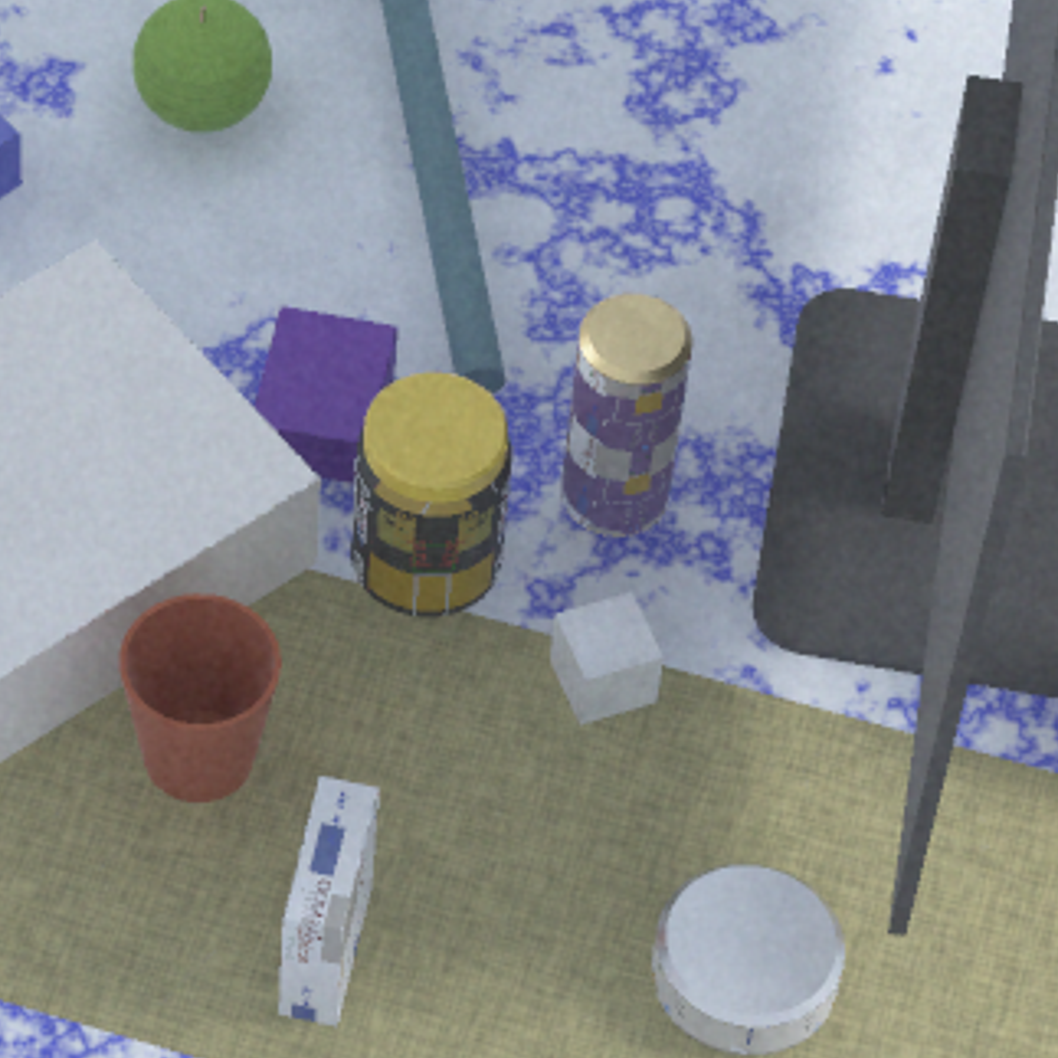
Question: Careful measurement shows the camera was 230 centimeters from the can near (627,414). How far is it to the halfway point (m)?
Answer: Going by the figure you gave, it's 1.15 m.

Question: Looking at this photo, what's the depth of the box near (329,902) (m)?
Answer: The depth is 2.16 m.

